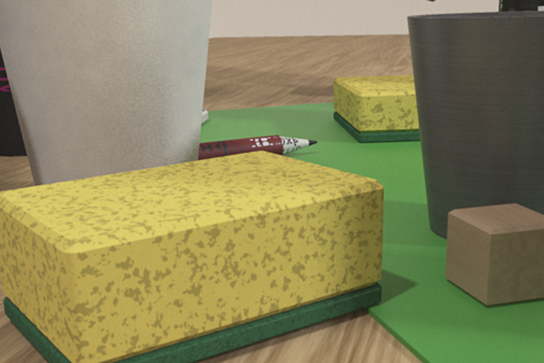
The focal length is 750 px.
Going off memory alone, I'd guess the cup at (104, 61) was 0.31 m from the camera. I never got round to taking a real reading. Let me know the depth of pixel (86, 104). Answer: 0.275 m
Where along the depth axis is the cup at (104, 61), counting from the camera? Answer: 0.27 m
